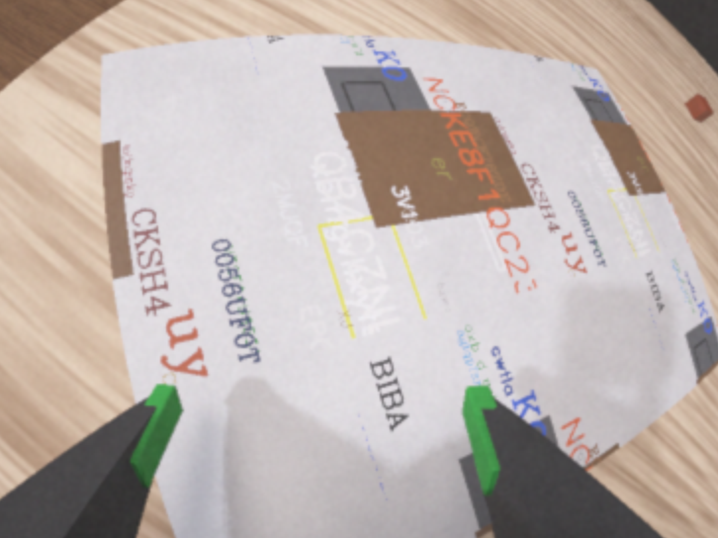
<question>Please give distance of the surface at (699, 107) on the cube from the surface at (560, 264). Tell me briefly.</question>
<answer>They're about 29 centimeters apart.</answer>
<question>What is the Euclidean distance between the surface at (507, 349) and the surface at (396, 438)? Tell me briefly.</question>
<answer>Close to 5.3 centimeters.</answer>
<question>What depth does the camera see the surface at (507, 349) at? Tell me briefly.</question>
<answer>It's roughly 15 centimeters from the lens.</answer>
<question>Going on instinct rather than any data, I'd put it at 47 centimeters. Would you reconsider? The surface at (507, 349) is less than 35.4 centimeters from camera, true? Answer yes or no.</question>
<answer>Yes</answer>
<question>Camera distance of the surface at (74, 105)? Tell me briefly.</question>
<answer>The camera is 13.2 centimeters from the surface at (74, 105).</answer>
